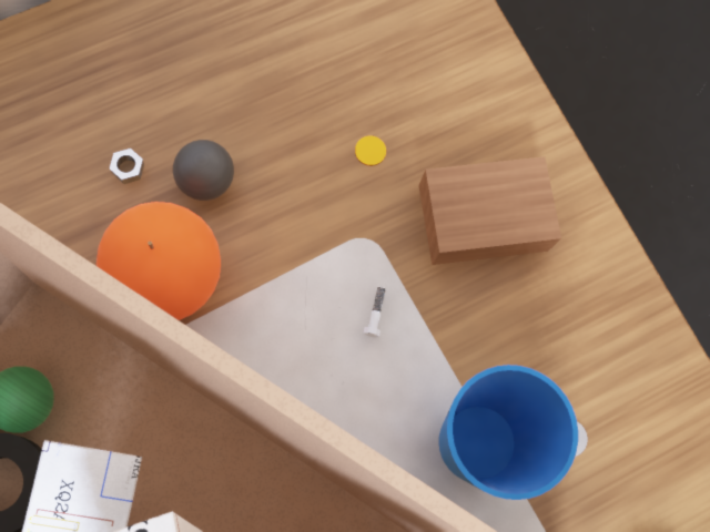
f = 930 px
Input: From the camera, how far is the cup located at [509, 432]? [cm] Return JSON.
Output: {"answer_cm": 59.6}
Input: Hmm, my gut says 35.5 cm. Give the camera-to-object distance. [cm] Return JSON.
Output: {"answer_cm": 59.6}
